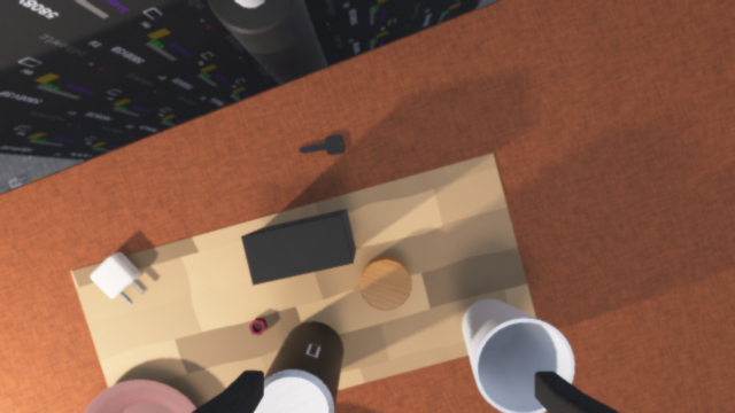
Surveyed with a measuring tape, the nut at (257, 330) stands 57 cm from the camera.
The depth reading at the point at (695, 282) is 56.7 cm.
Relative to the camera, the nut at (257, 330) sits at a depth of 57 cm.
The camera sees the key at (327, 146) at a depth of 55.6 cm.
